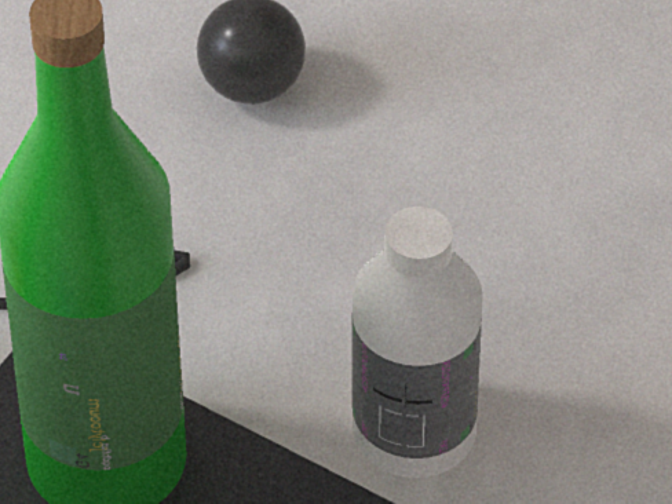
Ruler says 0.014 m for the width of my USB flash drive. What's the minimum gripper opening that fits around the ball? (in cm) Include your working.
Distance from the camera ≈ 161.7 cm
Edges: (213, 11), (289, 87)
Size in the image = √((289 - 213)² + (87 - 11)²) = 107 px
Focal length ≈ 3150 px
Actual size = distance from the camera × size in the image / focal length = 161.7 × 107 / 3150 = 5.5 cm
